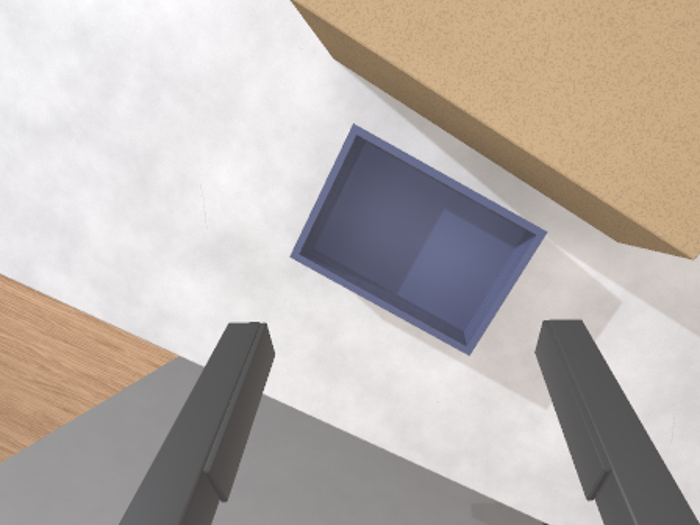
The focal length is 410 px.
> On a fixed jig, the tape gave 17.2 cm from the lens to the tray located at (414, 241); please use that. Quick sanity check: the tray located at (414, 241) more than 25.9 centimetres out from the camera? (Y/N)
N.
